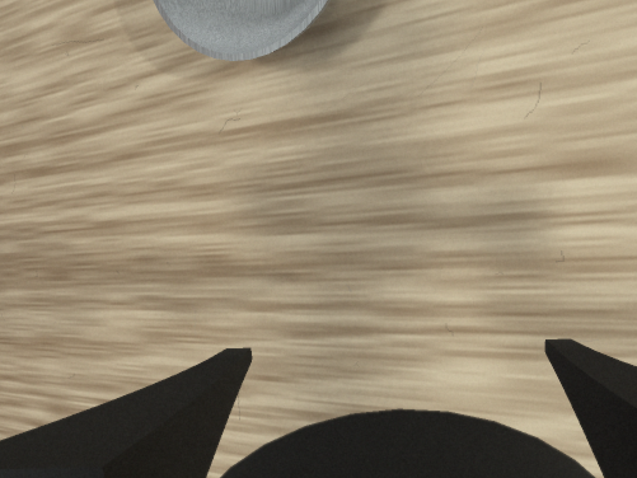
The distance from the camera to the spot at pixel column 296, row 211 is 25 cm.
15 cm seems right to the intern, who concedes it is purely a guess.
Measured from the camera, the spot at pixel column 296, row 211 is 25 cm away.
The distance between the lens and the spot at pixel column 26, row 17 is 33 cm.
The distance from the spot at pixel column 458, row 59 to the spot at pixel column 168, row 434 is 18 cm.
